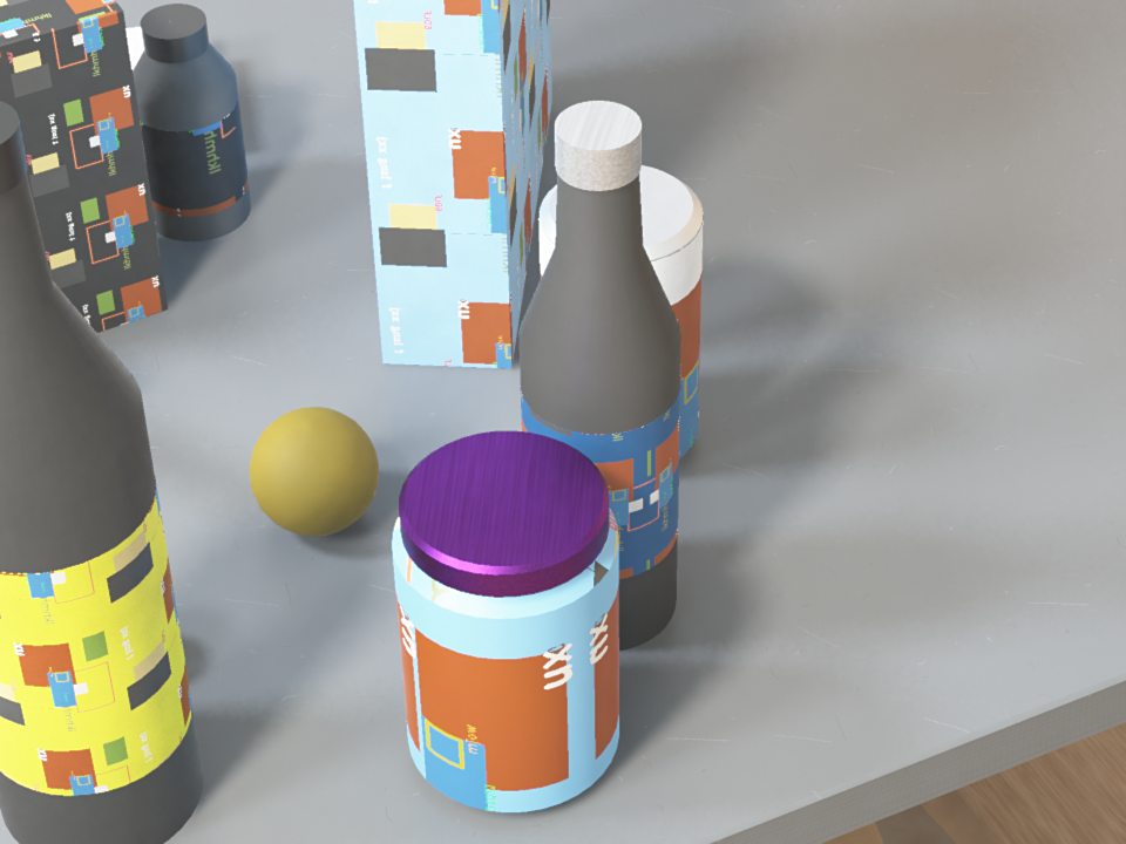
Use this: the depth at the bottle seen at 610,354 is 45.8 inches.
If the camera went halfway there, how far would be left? 22.9 inches
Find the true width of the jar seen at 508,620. roughly 3.9 inches
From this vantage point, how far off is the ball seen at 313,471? roughly 51.3 inches
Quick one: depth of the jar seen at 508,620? roughly 43.8 inches
